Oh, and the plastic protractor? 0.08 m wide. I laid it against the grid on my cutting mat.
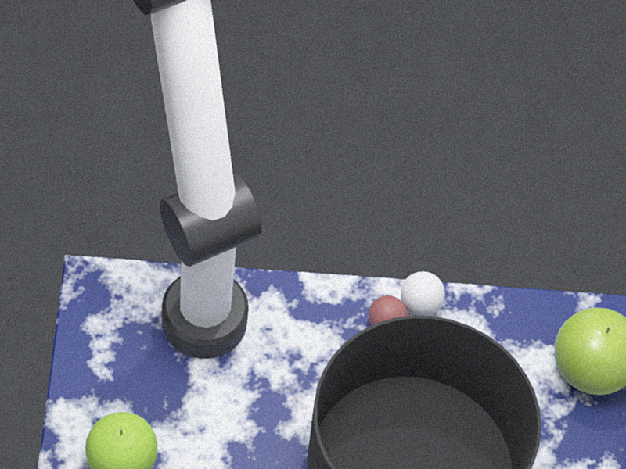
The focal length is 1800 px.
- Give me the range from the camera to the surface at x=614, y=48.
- 2.85 m.
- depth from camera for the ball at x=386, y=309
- 1.71 m.
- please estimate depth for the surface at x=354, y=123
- 2.74 m.
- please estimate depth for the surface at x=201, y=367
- 1.7 m.
